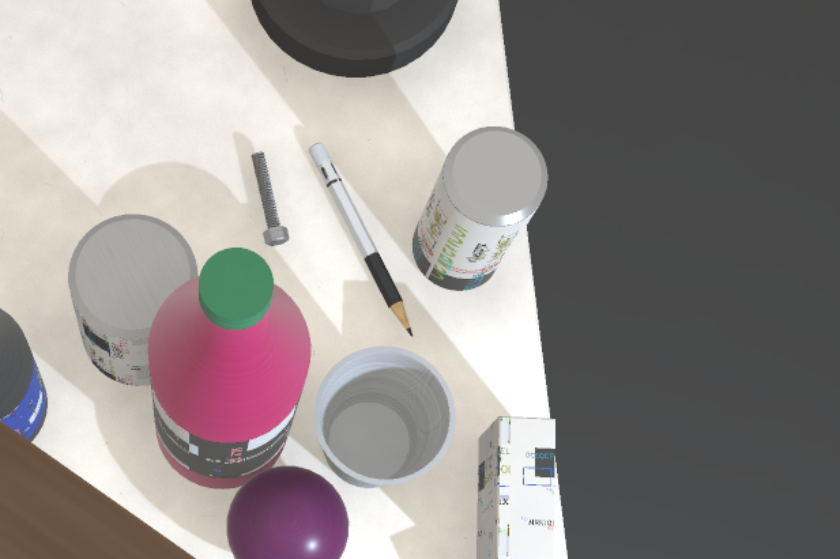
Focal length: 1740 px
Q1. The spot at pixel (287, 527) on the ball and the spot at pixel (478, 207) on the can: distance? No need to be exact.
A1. 19 cm

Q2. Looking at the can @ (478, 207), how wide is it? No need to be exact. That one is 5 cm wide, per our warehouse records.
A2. 5 cm

